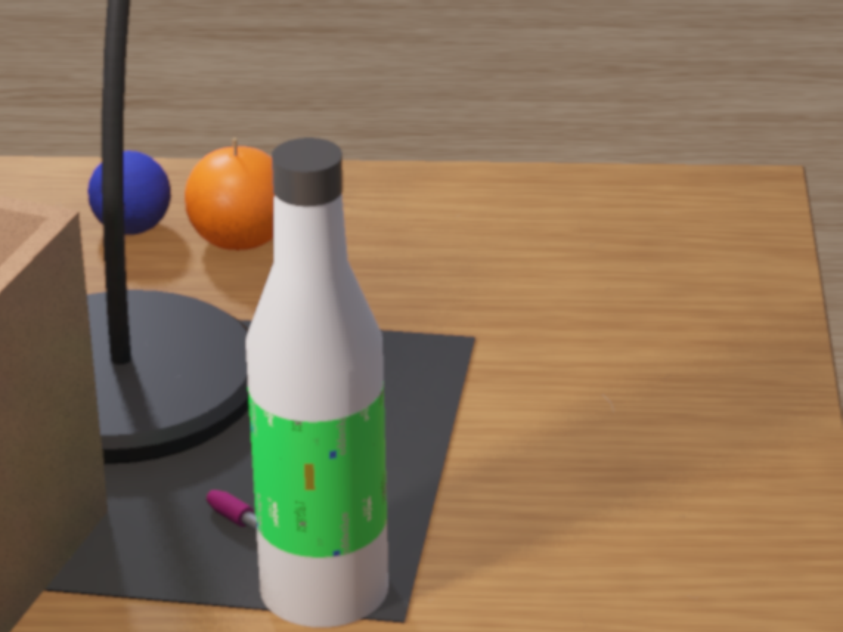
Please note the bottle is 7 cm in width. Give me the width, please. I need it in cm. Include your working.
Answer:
Physical size ≈ 7.0 cm (given)
There's nothing to calculate: the width is 7.0 cm.
